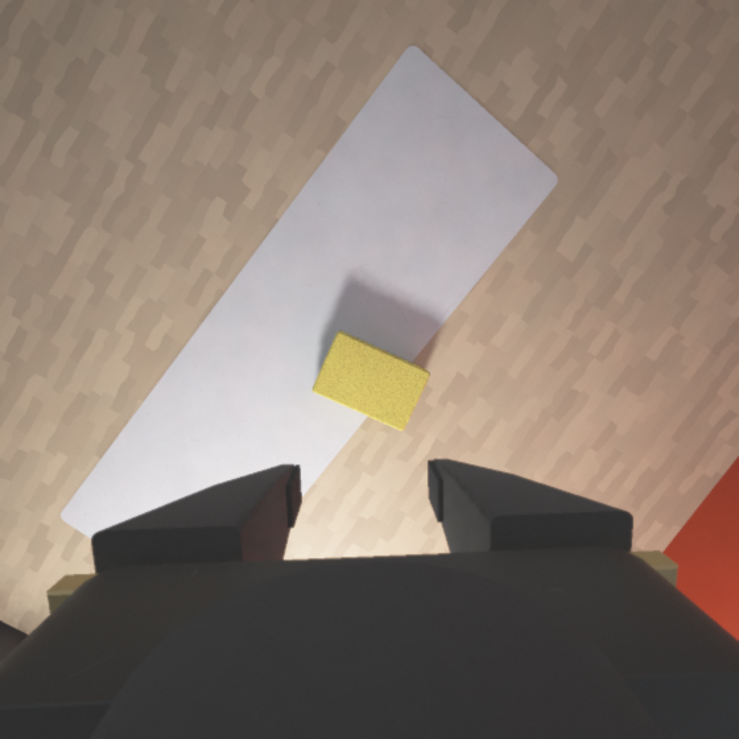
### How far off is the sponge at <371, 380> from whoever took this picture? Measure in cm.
approx. 41.2 centimetres

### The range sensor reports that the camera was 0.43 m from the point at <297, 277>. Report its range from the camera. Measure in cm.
43 centimetres

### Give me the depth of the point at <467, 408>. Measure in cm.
approx. 45.7 centimetres

